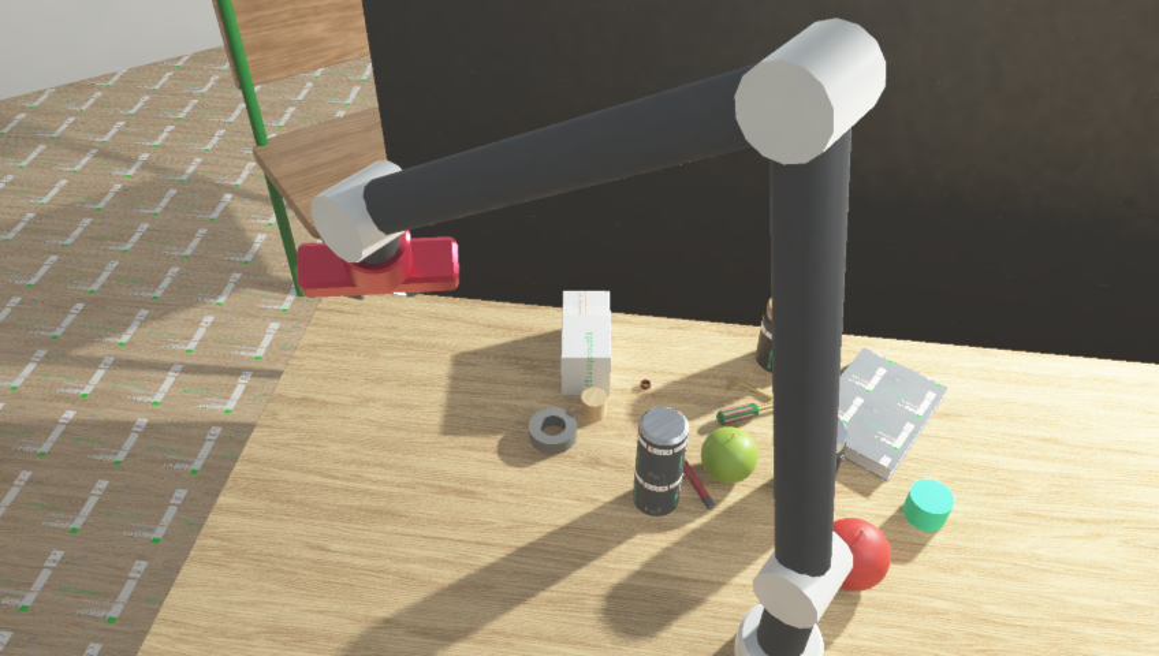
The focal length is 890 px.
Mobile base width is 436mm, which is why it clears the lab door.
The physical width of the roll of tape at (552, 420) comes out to 56mm.
